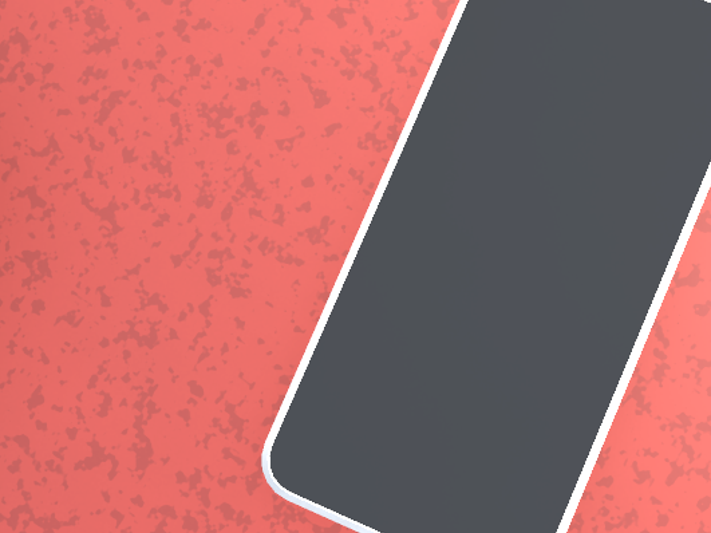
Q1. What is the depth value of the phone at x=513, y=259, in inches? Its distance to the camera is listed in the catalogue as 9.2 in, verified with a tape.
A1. 9.2 in

